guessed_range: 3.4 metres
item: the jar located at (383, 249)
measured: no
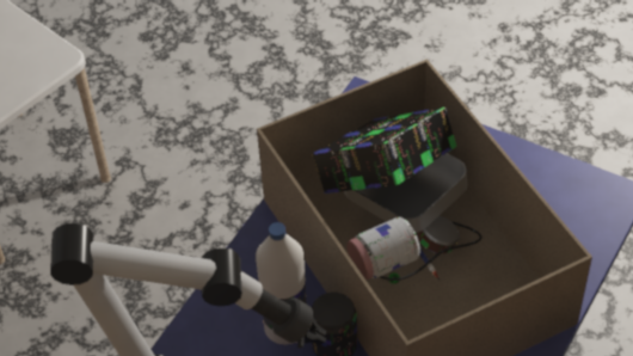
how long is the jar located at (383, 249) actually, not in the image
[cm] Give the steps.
Depth ~ 256.1 cm
Opposite edges: (354, 262), (415, 234)
Size in pixels = sqrt((415 - 354)**2 + (262 - 234)**2) = 67 px
Focal length ~ 1340 px
Actual size = depth * size in pixels / focal length = 256.1 * 67 / 1340 = 12.8 cm
